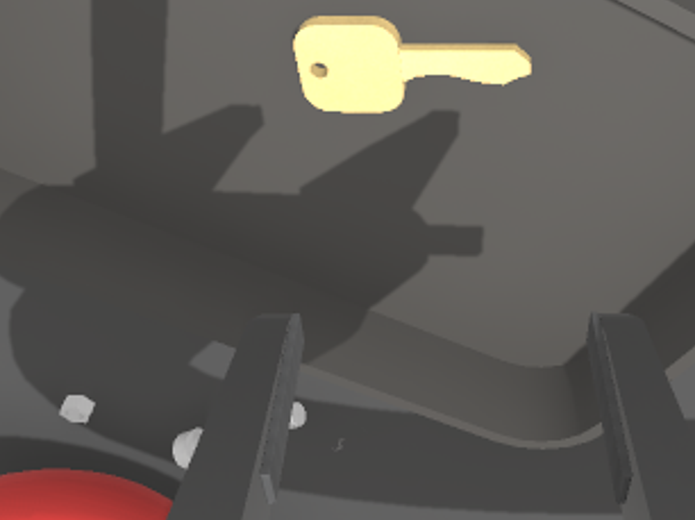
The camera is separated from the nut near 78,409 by 11.7in.
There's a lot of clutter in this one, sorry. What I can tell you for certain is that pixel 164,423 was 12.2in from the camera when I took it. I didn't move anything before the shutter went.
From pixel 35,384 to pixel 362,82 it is 7.6in.
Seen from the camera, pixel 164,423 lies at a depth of 12.2in.
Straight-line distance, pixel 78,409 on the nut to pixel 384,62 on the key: 7.6in.
